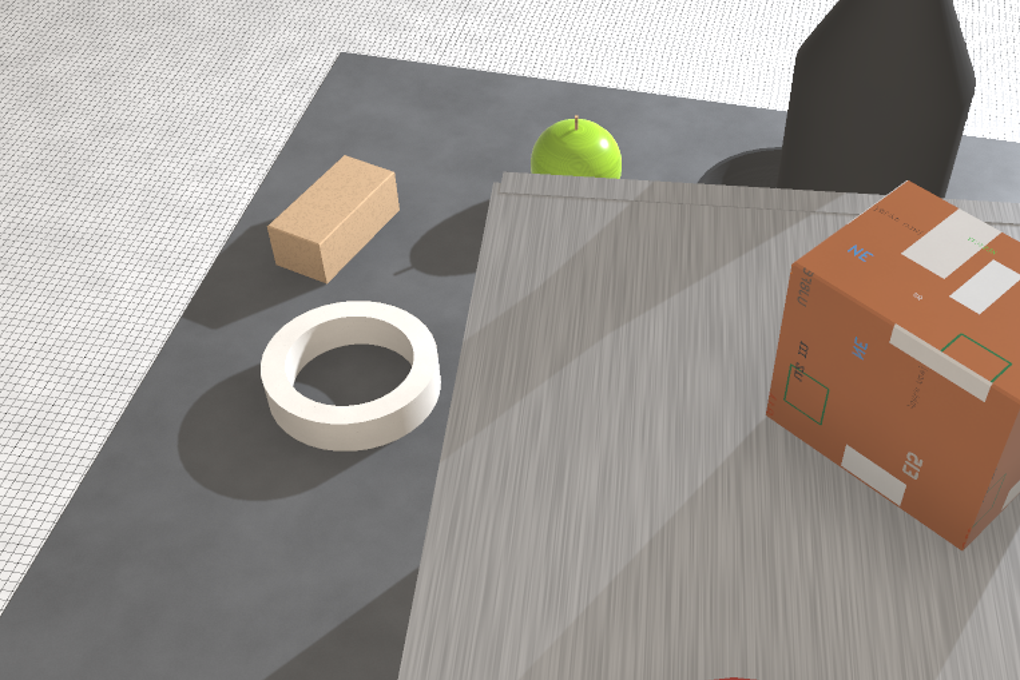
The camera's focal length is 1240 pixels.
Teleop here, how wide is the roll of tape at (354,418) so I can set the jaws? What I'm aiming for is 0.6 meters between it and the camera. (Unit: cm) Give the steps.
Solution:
Distance from the camera ~ 73.5 cm
Endpoints: (267, 396), (436, 354)
Size in the image = sqrt((436 - 267)**2 + (396 - 354)**2) = 174 px
Actual size = distance from the camera * size in the image / focal length = 73.5 * 174 / 1240 = 10.3 cm
